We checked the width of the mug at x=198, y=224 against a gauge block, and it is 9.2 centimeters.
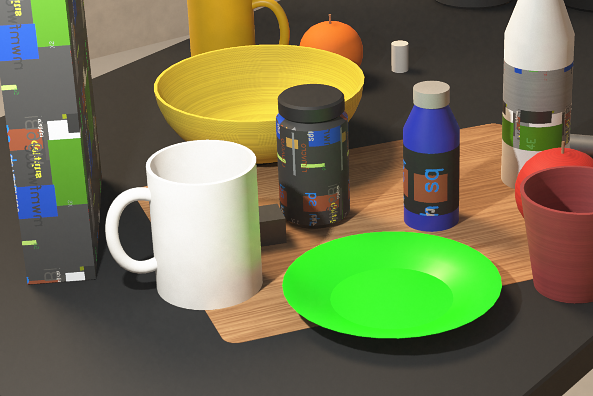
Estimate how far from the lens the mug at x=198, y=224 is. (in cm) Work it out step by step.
Physical size = 9.2 cm, as given
Endpoints: (106, 230), (259, 222)
Size in pixels = √((259 − 106)² + (230 − 222)²) = 153 px
Focal length ≈ 1490 px
Distance = focal length × physical size ÷ size in pixels = 1490 × 9.2 ÷ 153 = 89.6 cm
